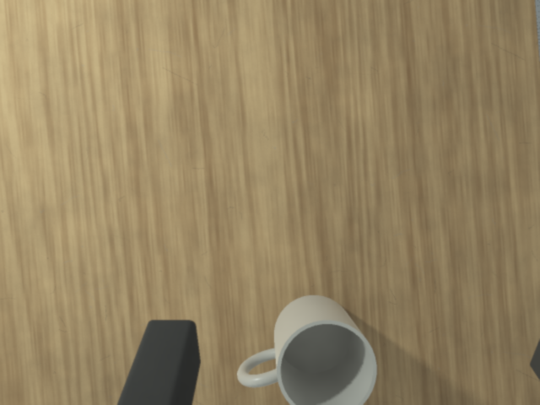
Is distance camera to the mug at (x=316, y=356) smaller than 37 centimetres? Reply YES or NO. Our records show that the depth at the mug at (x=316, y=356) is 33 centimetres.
YES
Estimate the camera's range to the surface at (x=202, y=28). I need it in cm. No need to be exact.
33
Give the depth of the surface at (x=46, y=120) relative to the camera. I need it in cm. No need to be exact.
33
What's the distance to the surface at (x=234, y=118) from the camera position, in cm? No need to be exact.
33
